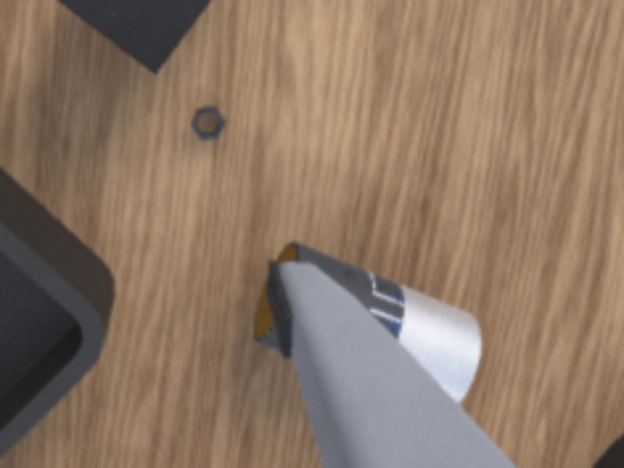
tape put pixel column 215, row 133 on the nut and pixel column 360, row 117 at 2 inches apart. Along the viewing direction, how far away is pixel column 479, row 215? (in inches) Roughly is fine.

Roughly 11 inches

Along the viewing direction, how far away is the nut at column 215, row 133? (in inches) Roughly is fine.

Roughly 10 inches

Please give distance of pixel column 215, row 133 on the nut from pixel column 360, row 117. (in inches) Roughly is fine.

2 inches

